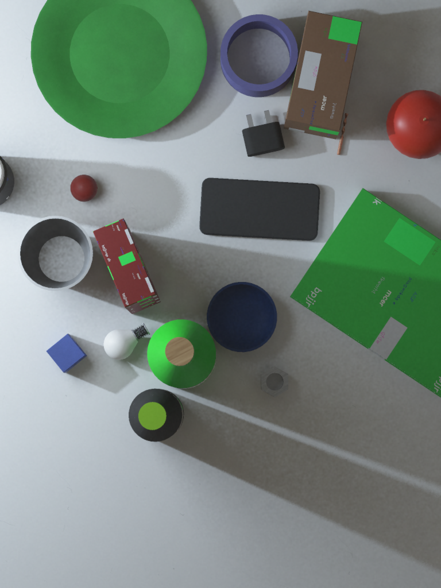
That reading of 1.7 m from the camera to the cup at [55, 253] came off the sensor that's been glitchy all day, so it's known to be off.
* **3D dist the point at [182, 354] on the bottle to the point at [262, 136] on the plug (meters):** 0.4
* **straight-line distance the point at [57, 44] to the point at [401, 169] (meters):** 0.4
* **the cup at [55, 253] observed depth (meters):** 2.3
